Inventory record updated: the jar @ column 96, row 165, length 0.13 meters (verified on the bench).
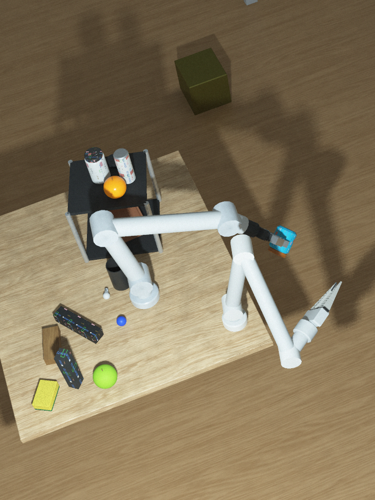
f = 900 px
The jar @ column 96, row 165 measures 0.06 meters across.
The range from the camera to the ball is 3.06 meters.
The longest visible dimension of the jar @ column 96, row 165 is 0.13 meters.
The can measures 0.05 meters across.
